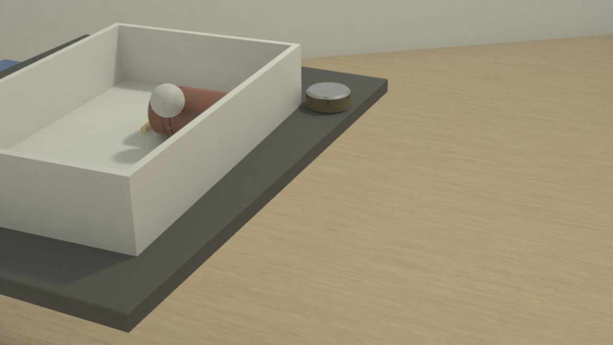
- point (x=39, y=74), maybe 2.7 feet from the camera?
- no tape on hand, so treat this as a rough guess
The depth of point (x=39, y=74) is 5.1 feet.
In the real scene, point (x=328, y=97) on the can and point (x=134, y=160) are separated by 1.3 feet, point to point.
